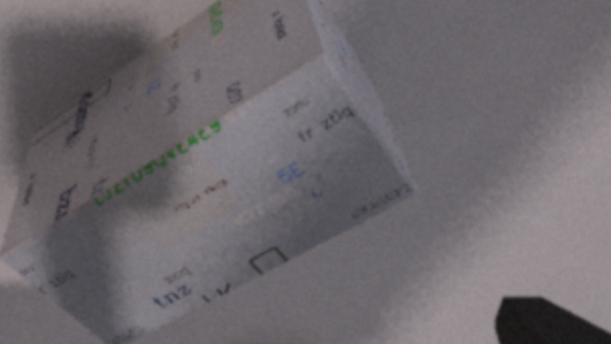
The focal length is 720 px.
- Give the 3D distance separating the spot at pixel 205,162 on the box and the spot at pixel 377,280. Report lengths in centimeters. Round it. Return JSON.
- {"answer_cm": 11}
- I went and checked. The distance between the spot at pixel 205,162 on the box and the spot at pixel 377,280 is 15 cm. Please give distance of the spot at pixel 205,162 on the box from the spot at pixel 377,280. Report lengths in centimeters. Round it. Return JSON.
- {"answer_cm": 15}
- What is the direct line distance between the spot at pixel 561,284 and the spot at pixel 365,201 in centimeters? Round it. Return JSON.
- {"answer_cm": 17}
